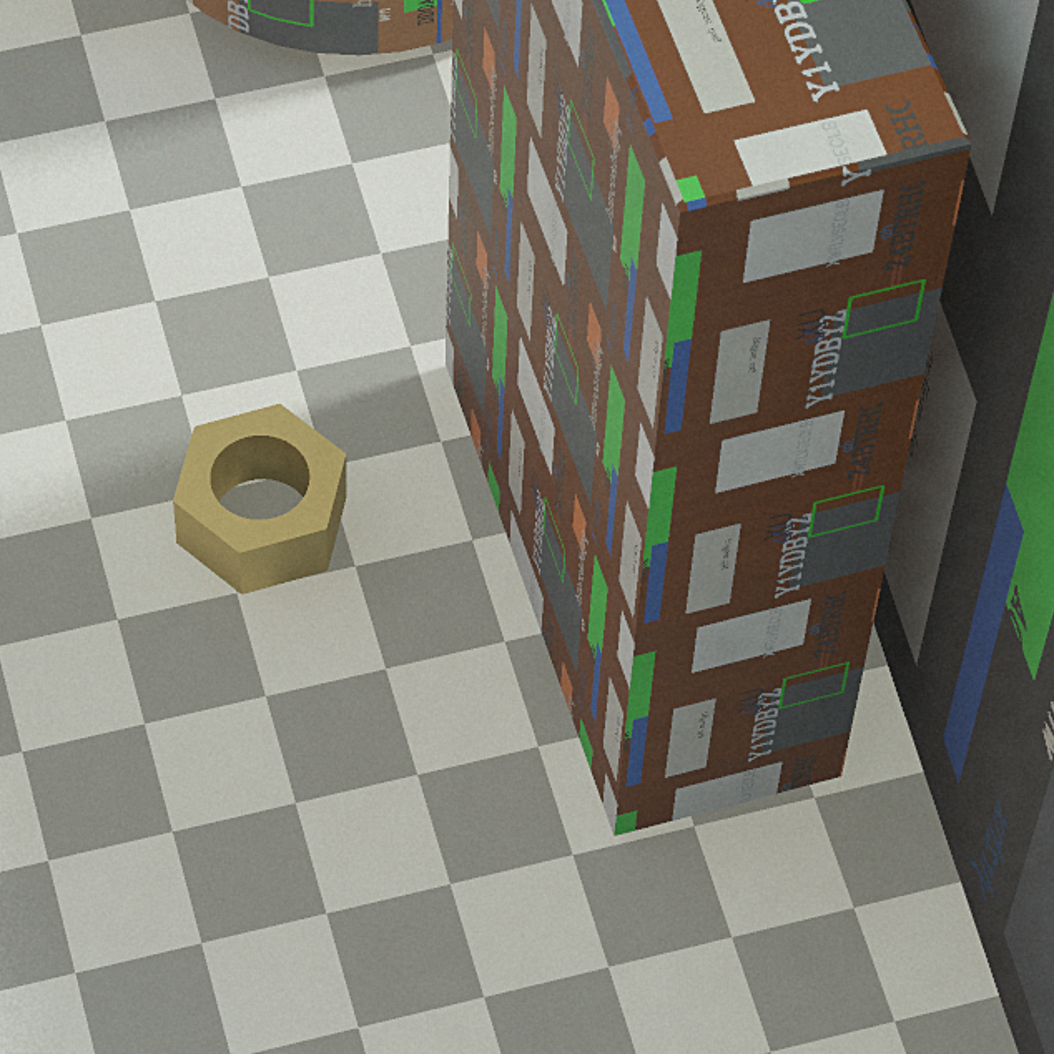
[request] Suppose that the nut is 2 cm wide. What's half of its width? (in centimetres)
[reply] That comes to 1 centimetre.
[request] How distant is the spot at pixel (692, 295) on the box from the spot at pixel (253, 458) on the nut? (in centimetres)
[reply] Measured point to point, the spot at pixel (253, 458) on the nut and the spot at pixel (692, 295) on the box are 12.4 centimetres apart.
